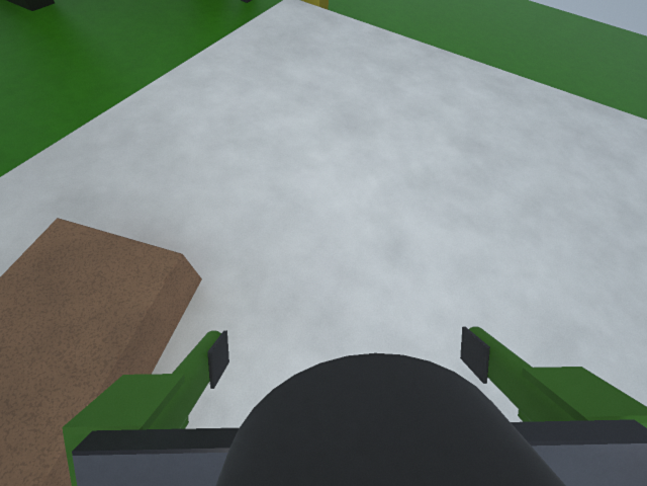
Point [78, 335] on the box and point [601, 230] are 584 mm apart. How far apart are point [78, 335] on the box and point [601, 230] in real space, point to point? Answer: 584 mm.
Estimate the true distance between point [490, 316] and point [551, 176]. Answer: 277 mm.
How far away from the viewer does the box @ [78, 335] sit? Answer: 185 mm.
